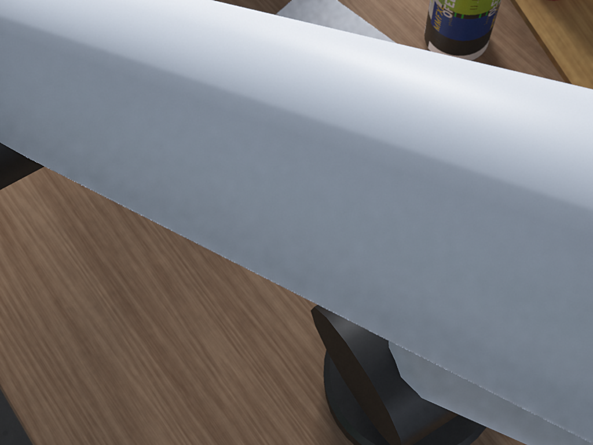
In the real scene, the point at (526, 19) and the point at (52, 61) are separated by 0.516 meters, point to point.
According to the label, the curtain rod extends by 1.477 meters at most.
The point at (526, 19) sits 0.644 meters from the camera.
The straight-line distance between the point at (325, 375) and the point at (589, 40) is 0.355 meters.
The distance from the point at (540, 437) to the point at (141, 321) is 0.373 meters.
